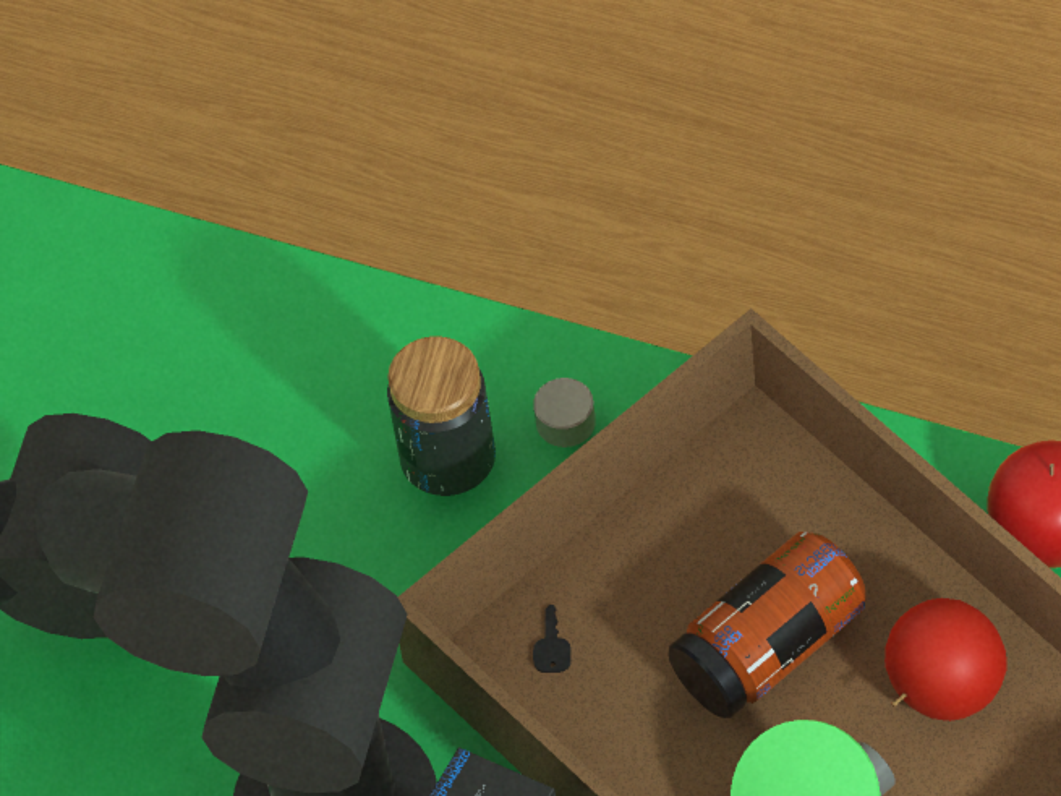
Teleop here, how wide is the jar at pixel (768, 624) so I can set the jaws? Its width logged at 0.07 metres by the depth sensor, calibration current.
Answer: 0.07 metres
